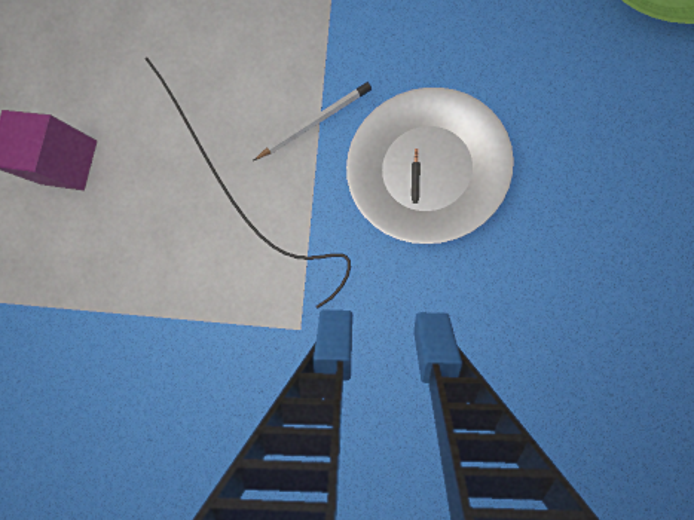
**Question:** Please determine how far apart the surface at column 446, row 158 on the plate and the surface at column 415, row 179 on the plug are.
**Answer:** Looks like 3.6cm.

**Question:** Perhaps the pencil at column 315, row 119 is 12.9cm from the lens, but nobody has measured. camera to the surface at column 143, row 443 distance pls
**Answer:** Looks like 36.5cm.

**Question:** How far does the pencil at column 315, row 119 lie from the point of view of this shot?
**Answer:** Around 37.3cm.

